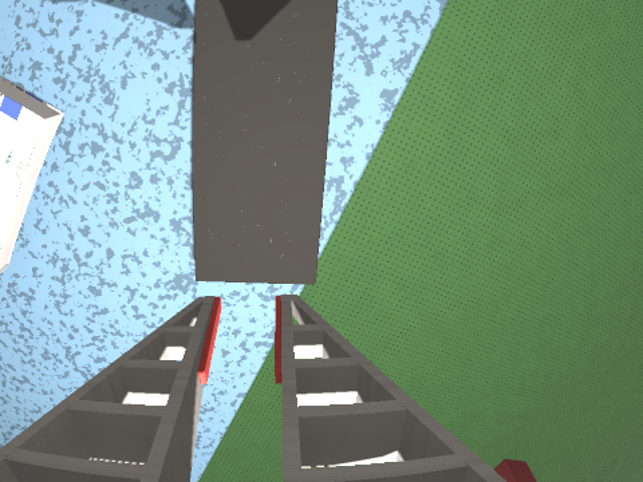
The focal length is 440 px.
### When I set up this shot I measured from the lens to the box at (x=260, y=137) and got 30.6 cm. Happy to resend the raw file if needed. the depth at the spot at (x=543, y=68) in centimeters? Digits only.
108.6

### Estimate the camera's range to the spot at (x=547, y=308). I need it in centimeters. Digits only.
142.6

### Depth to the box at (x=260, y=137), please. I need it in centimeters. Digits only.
30.6

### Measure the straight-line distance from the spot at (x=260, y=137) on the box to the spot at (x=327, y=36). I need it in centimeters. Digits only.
8.7

